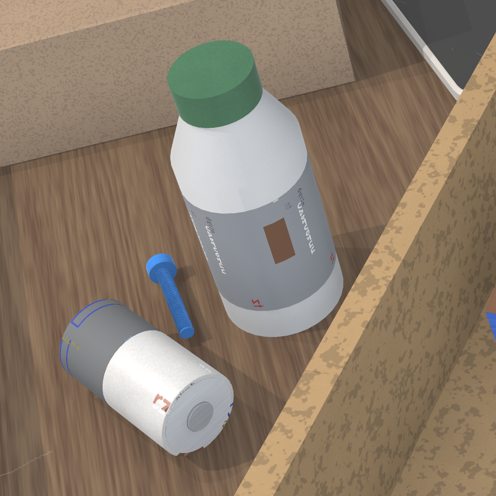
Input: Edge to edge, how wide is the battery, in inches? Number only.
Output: 1.3
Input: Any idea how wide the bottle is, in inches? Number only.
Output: 1.8
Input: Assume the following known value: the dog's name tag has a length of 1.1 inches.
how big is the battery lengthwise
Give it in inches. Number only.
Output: 2.7
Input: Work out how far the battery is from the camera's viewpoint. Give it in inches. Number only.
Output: 20.2
